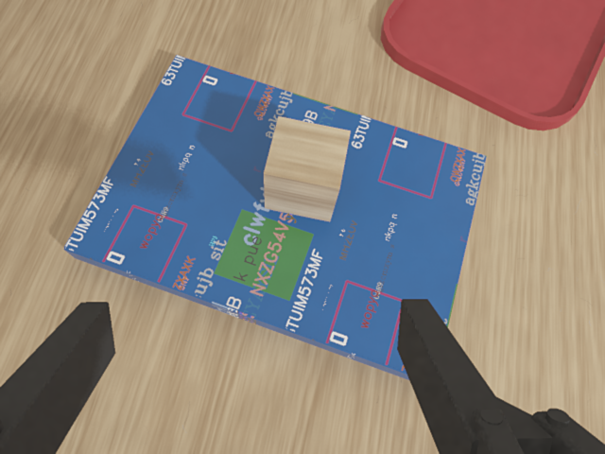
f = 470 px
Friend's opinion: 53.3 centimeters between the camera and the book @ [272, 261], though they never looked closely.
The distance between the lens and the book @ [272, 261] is 29 centimeters.
